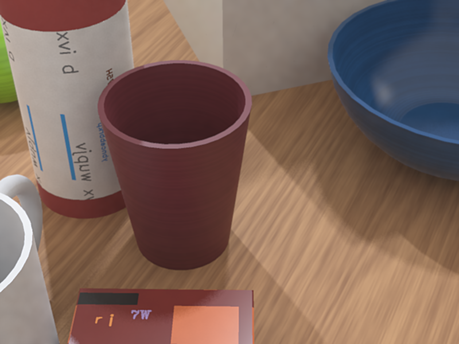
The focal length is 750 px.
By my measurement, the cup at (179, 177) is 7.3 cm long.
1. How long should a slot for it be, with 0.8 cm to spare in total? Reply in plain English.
That would be 8.1 cm.
